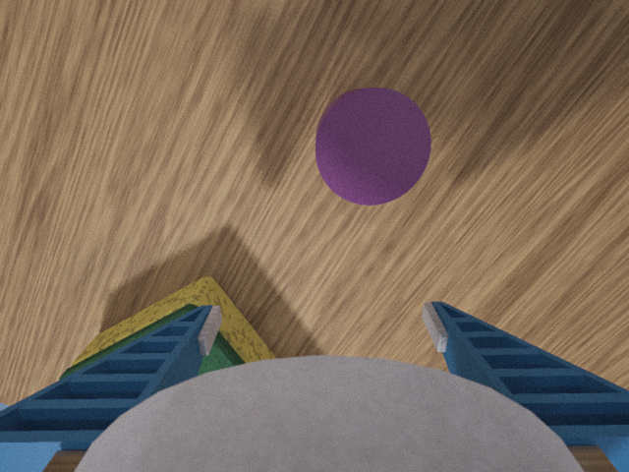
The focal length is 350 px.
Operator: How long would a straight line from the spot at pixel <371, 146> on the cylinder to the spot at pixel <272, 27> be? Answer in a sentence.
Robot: A string stretched from the spot at pixel <371, 146> on the cylinder to the spot at pixel <272, 27> would measure 2 in.
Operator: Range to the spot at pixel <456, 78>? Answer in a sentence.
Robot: Relative to the camera, the spot at pixel <456, 78> sits at a depth of 4.5 in.
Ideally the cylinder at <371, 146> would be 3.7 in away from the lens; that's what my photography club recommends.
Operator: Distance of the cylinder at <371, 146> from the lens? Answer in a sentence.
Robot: The z-distance from the camera to the cylinder at <371, 146> is 4 in.
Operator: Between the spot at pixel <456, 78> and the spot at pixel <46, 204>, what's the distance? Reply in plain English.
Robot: Straight-line distance, the spot at pixel <456, 78> to the spot at pixel <46, 204>: 6.1 in.
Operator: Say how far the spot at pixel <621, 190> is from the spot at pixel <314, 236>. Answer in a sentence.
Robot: Measured point to point, the spot at pixel <621, 190> and the spot at pixel <314, 236> are 4.6 in apart.
